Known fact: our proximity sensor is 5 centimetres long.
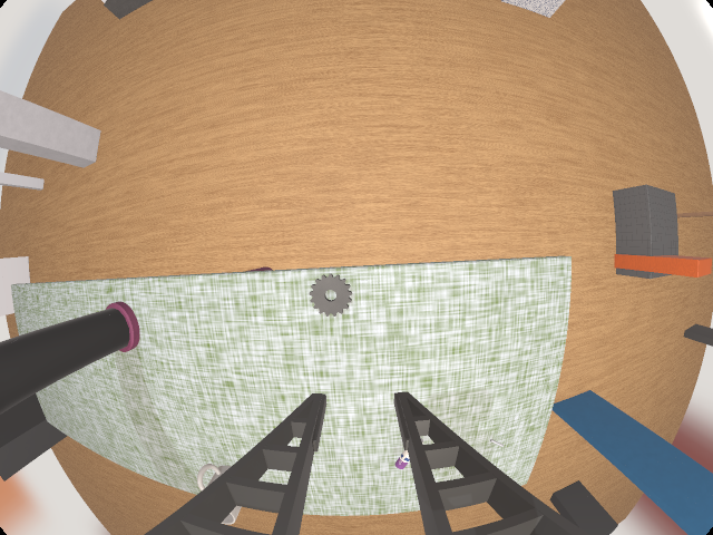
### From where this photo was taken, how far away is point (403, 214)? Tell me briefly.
Around 120 centimetres.

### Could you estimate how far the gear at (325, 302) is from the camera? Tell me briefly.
34.8 centimetres or so.

